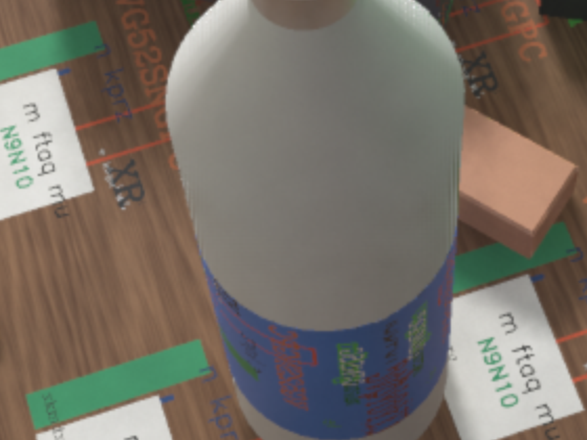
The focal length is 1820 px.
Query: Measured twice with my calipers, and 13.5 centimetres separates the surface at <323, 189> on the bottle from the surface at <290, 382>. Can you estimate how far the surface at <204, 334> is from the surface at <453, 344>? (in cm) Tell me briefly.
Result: I get 9.5 centimetres.
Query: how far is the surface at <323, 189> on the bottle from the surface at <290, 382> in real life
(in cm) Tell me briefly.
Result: It comes to 13.5 centimetres.
